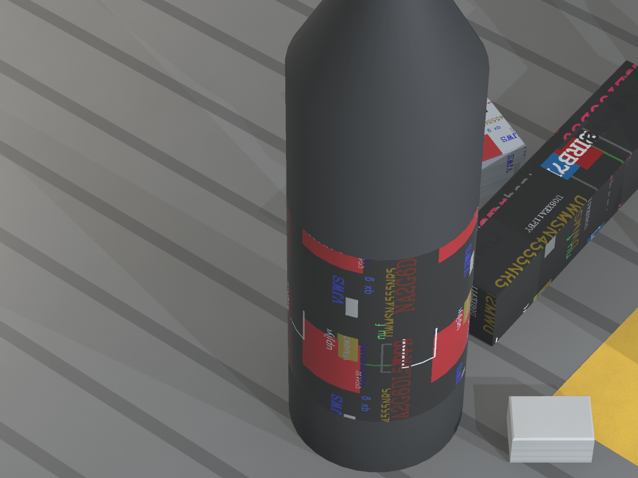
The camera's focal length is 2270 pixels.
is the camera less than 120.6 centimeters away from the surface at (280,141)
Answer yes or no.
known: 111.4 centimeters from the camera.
Yes.
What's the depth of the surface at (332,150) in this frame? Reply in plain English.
Relative to the camera, the surface at (332,150) sits at a depth of 84.2 centimeters.
